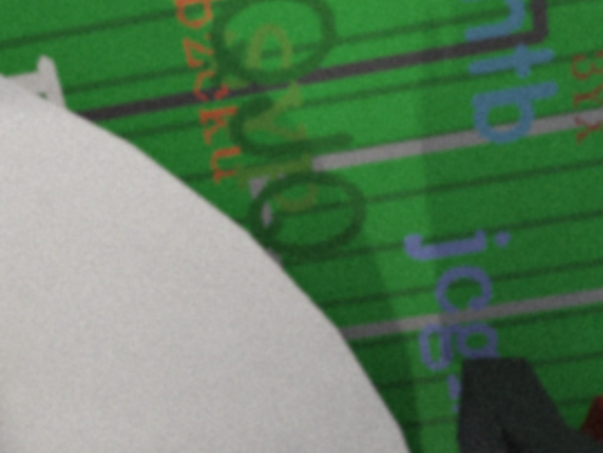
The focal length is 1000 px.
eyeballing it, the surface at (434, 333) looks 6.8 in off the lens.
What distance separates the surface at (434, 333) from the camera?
7.2 in
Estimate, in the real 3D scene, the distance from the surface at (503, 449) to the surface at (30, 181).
3.3 in
